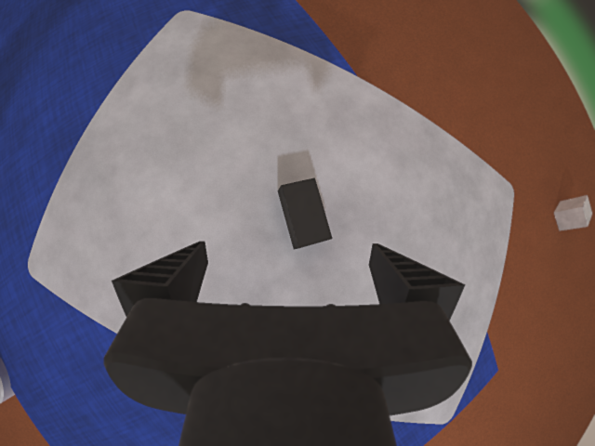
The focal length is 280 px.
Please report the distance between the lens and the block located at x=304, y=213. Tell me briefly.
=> The depth is 275 mm.
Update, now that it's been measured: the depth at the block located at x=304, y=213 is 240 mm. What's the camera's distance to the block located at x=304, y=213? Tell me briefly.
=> I'll go with the given 240 mm.
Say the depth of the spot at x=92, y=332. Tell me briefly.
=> The depth is 204 mm.
